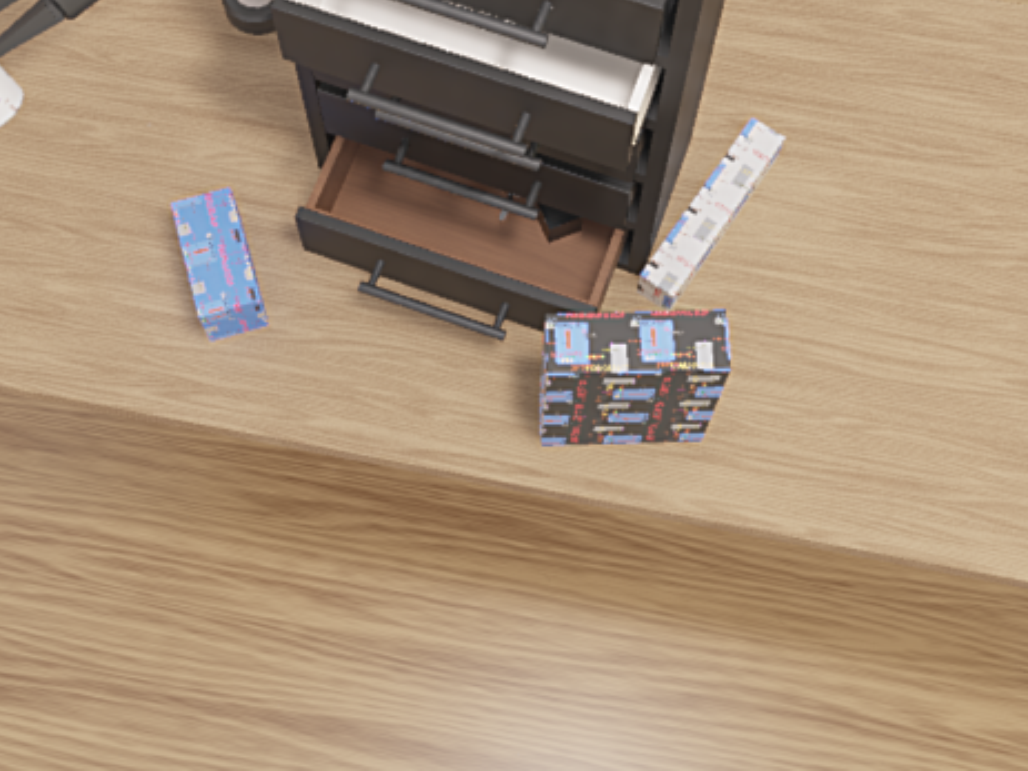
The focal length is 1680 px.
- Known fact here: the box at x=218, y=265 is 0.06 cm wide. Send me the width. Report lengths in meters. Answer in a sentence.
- 0.06 cm can't be right. It looks like about 0.06 meters.
